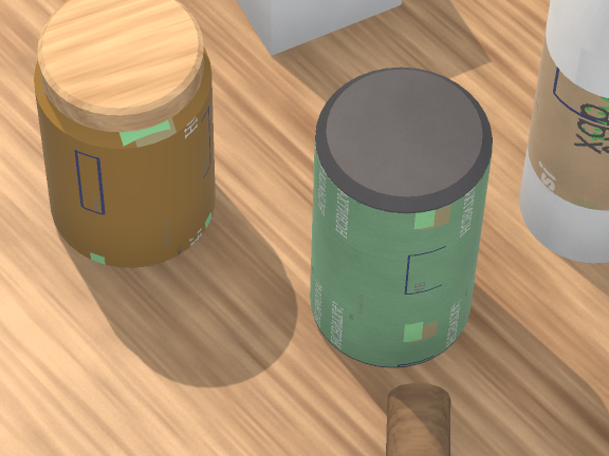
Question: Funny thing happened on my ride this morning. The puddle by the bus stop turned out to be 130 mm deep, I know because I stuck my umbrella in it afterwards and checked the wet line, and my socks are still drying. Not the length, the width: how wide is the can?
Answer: My estimate is 64 mm.

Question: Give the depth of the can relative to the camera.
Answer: Somewhere near 863 mm.

